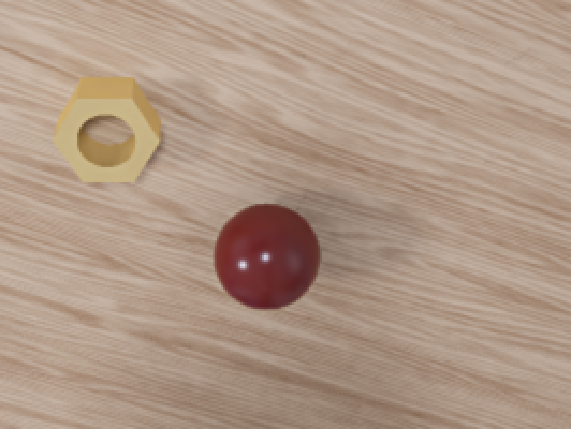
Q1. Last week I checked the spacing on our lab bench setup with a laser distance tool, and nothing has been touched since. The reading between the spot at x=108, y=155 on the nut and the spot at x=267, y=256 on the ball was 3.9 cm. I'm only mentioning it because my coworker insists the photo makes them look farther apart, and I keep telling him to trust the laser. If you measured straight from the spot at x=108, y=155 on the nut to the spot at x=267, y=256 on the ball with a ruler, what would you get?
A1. 3.9 cm

